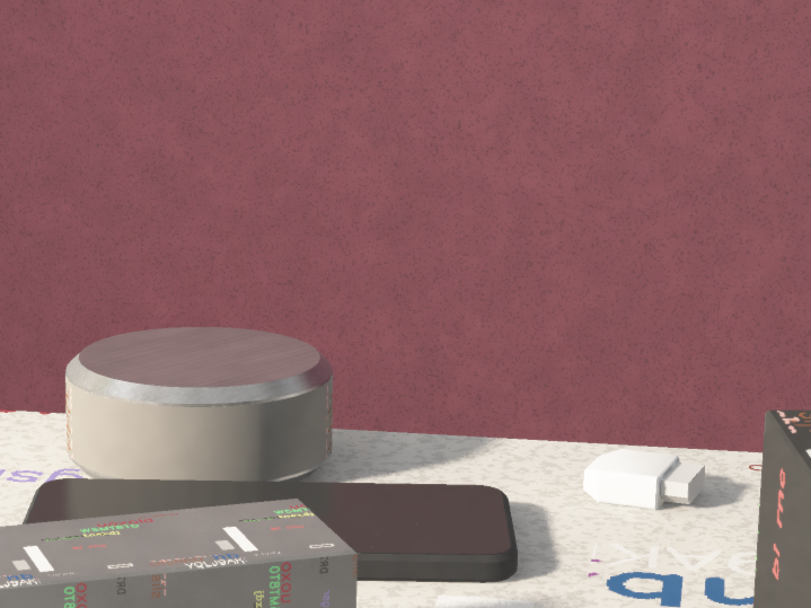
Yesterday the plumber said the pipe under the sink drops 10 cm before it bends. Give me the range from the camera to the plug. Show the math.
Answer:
Real size ≈ 3.6 cm
Opposite edges: (584, 472), (702, 486)
Apparent size = √((702 − 584)² + (486 − 472)²) = 119 px
Focal length ≈ 2510 px
Depth = focal length × real size / apparent size = 2510 × 3.6 / 119 = 75.9 cm
